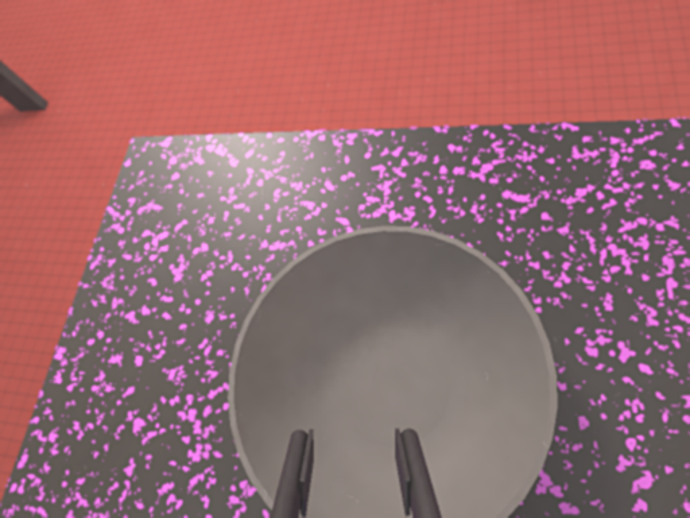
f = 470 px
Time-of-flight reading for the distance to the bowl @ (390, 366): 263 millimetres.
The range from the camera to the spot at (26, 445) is 297 millimetres.
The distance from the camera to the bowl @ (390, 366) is 263 millimetres.
